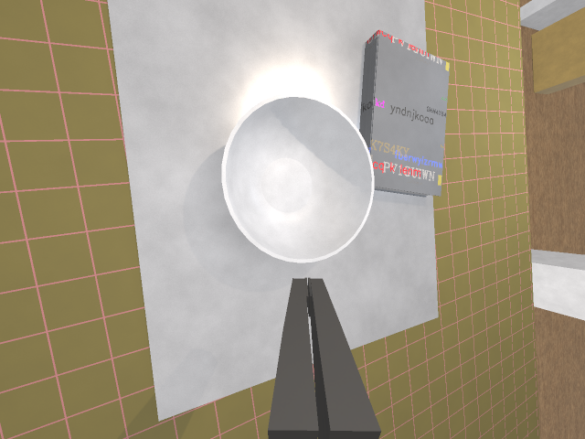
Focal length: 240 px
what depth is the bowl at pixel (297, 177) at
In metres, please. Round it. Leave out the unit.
0.24
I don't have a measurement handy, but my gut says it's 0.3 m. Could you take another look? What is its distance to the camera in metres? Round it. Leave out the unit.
0.24
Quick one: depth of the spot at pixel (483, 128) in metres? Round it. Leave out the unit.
0.37
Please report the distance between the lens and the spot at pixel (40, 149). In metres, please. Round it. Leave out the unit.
0.17
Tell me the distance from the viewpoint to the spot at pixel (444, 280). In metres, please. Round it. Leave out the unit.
0.34
